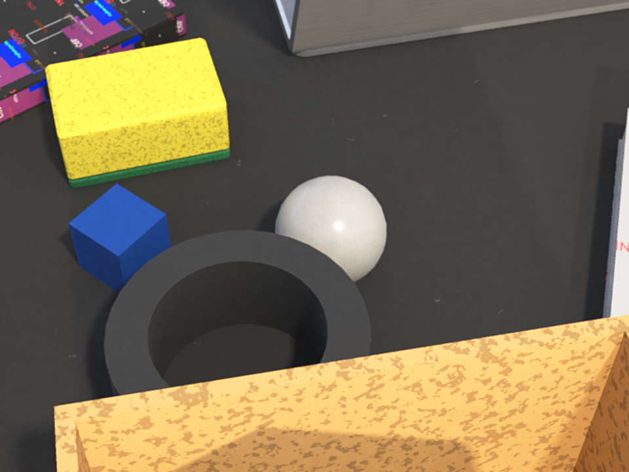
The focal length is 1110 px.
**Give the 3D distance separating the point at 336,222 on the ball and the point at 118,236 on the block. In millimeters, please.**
about 103 mm

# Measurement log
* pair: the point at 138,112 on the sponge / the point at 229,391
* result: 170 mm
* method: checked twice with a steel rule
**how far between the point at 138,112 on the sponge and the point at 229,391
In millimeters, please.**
170 mm

